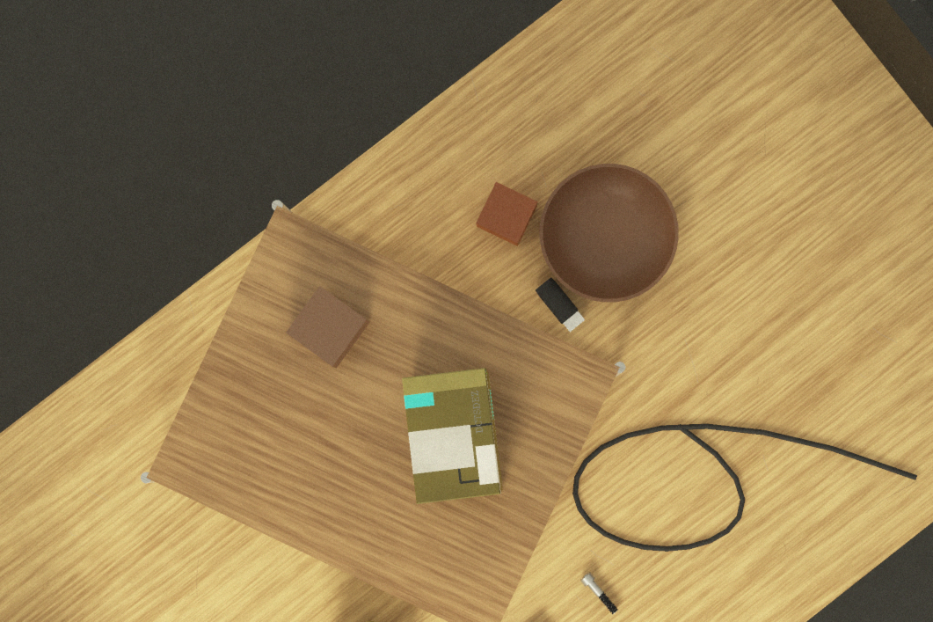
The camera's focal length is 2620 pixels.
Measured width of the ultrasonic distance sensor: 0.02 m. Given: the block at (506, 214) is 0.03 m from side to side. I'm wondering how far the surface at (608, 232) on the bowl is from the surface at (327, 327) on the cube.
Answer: It comes to 0.25 m.
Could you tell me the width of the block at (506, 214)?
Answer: 0.03 m
